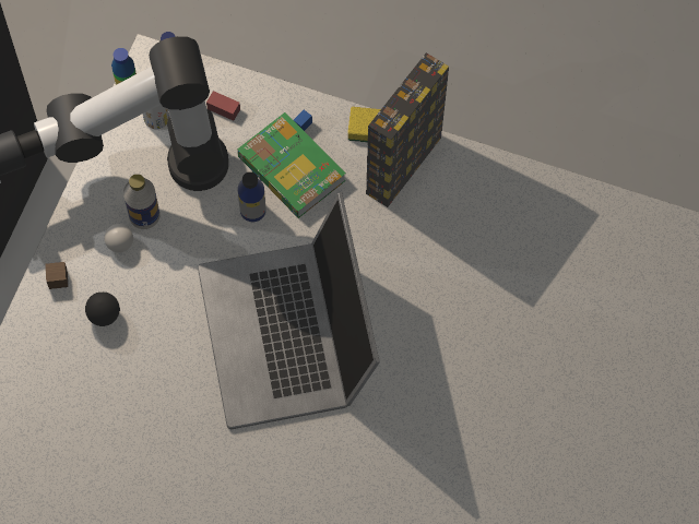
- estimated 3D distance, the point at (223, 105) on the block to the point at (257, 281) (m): 0.39
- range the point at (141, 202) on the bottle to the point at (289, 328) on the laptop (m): 0.37
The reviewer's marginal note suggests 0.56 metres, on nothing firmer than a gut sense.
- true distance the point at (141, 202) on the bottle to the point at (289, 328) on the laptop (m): 0.37
